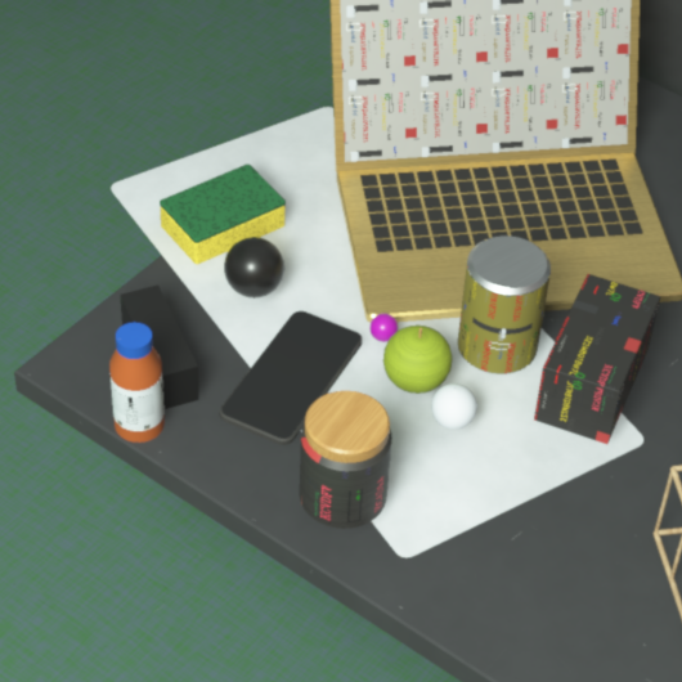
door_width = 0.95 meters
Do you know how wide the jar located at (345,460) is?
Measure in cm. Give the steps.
Distance ~ 149.0 cm
Opposite edges: (300, 457), (388, 462)
Size in the image = sqrt((388 - 300)**2 + (462 - 457)**2) = 88 px
Focal length ~ 1830 px
True size = distance * size in the image / focal length = 149.0 * 88 / 1830 = 7.2 cm
